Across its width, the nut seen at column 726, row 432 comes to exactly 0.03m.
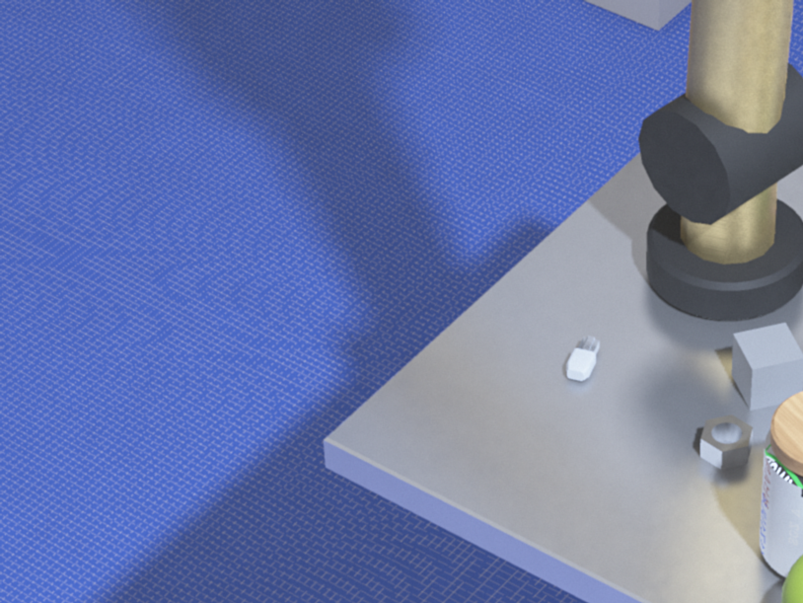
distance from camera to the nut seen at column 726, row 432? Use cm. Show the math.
True size ≈ 3.0 cm (from the question)
Edge pixels: (700, 442), (751, 442)
Apparent size = 751 - 700 = 51 px
Focal length ≈ 3100 px
Distance = focal length · true size / apparent size = 3100 · 3.0 / 51 = 182.4 cm
